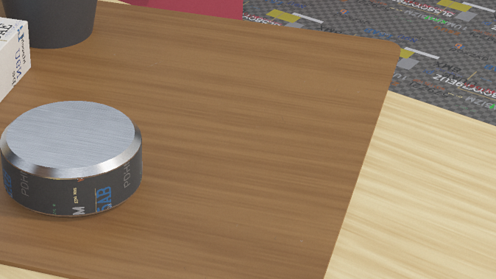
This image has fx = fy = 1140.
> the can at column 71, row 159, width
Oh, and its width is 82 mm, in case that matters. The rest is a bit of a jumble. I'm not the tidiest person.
82 mm.
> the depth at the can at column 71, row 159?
659 mm.
